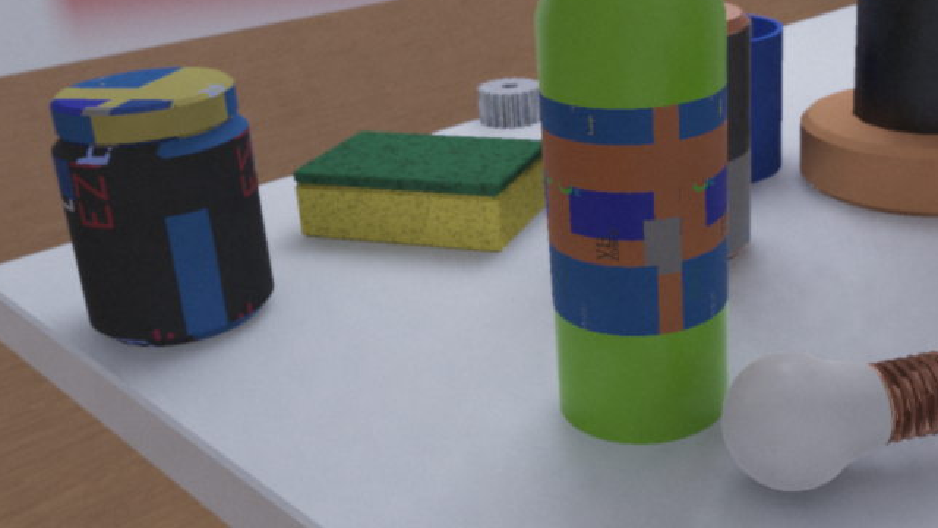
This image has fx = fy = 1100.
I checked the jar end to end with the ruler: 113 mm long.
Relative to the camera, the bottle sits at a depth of 324 mm.
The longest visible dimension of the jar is 113 mm.
